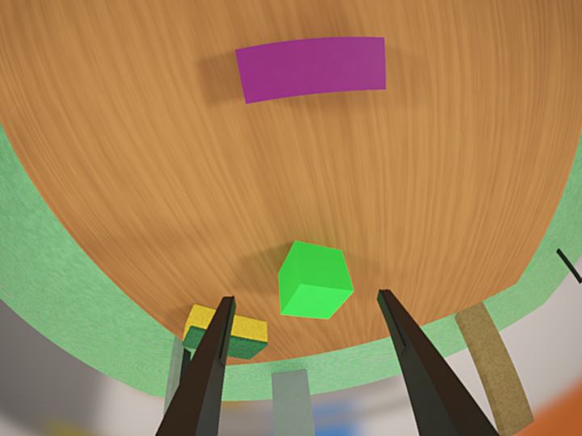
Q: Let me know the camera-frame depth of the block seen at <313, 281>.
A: 19.7 cm.
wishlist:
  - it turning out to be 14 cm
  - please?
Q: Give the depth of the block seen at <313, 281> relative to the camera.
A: 19.7 cm.
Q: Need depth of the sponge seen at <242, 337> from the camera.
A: 28.5 cm.
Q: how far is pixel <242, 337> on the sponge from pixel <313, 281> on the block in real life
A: 15.4 cm.
